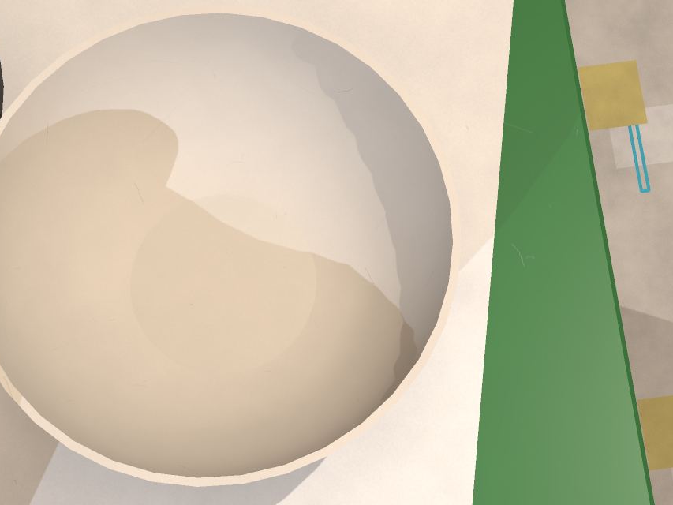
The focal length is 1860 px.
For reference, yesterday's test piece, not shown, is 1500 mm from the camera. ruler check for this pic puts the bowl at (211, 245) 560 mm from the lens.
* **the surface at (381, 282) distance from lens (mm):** 545
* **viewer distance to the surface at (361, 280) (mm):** 551
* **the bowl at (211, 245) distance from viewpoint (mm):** 560
